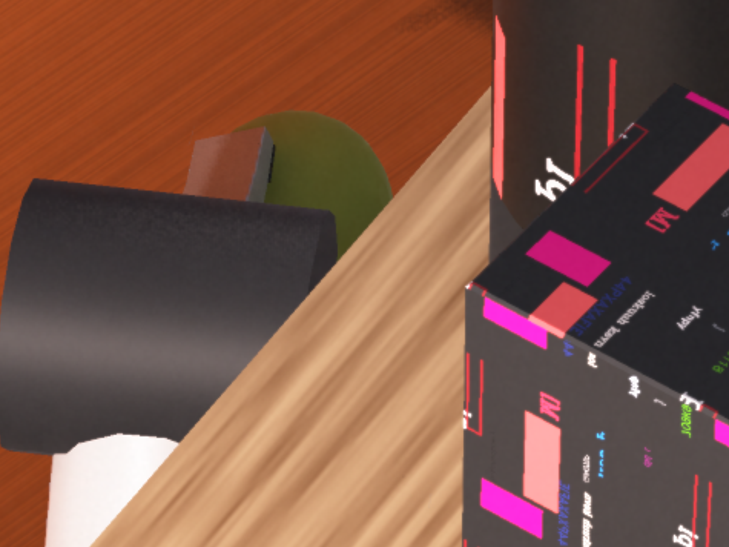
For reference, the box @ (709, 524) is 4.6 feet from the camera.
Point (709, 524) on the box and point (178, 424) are 2.1 feet apart.
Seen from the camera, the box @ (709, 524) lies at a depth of 4.6 feet.
